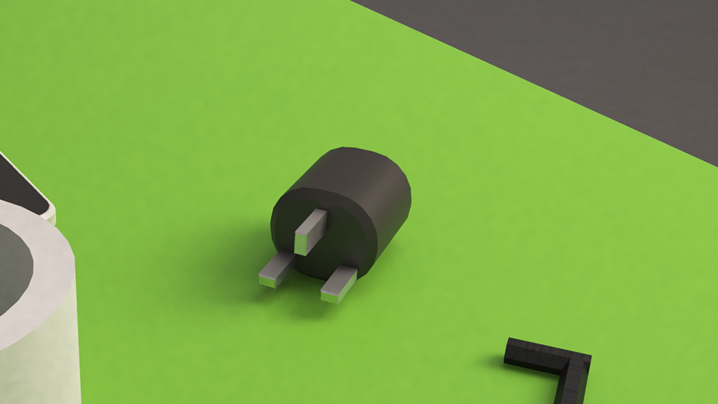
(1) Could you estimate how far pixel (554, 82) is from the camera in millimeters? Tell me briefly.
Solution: Somewhere near 2991 millimetres.
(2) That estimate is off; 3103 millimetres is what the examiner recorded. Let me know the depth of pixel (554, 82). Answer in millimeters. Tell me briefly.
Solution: The depth is 3103 millimetres.
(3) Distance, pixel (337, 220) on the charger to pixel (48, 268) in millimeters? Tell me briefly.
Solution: I get 115 millimetres.
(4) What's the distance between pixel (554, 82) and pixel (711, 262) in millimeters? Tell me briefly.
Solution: Straight line: 2721 millimetres.
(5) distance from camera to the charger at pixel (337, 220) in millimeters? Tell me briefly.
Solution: 386 millimetres.
